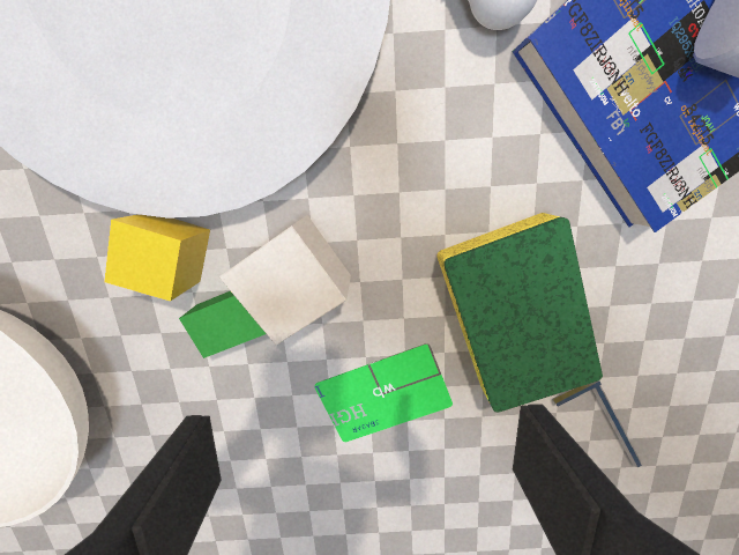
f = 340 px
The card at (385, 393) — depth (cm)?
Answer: The distance from the camera to the card at (385, 393) is 24 cm.
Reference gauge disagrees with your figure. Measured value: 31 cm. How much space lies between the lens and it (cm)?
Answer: The depth of the card at (385, 393) is 31 cm.
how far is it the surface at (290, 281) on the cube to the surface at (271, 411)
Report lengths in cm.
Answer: A straight line from the surface at (290, 281) on the cube to the surface at (271, 411) would be 16 cm long.
